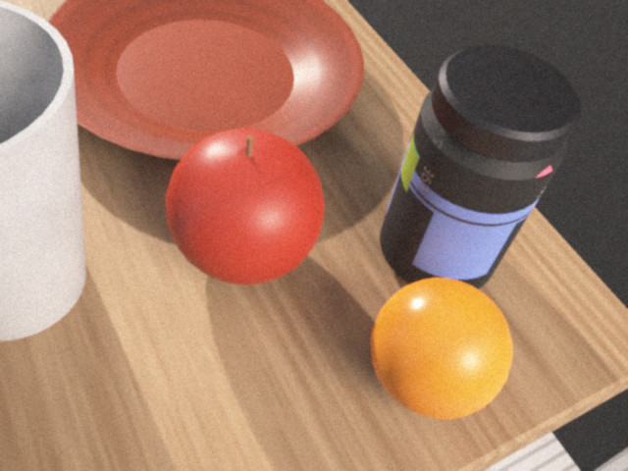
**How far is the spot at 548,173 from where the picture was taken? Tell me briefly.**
About 24.4 cm.

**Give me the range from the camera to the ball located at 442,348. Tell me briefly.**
Estimated at 23.2 cm.

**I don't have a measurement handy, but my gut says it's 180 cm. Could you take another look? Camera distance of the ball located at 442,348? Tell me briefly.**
Close to 23.2 cm.

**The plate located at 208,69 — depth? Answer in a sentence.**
It's roughly 38.9 cm from the lens.

